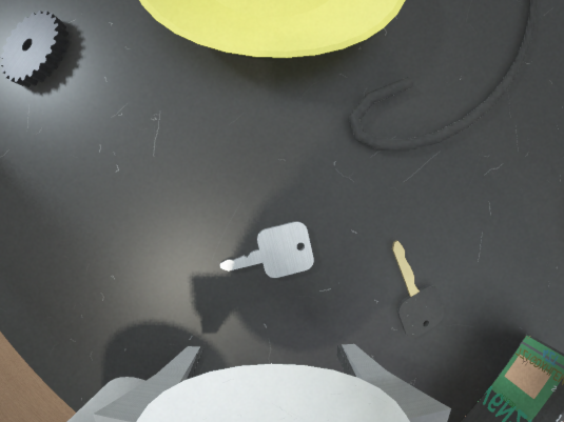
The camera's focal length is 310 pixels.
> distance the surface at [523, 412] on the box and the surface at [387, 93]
8.6 inches
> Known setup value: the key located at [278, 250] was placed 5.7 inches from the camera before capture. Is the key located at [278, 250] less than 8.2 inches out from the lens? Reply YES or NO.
YES
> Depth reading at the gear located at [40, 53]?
4.6 inches
